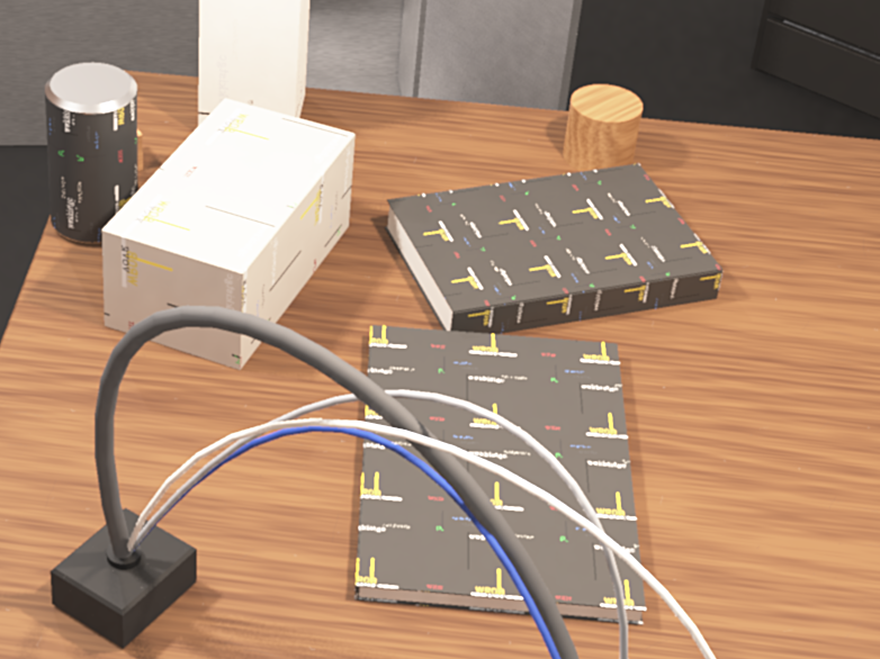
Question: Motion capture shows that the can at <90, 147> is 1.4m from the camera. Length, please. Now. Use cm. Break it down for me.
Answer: Depth: about 140.0 cm (your figure)
Opposite edges: (90, 63), (93, 244)
Span in the image = sqrt((93 - 90)^2 + (244 - 63)^2) = 181 px
Focal length: about 1890 px
Physical span = depth * span in the image / focal length = 140.0 * 181 / 1890 = 13.4 cm
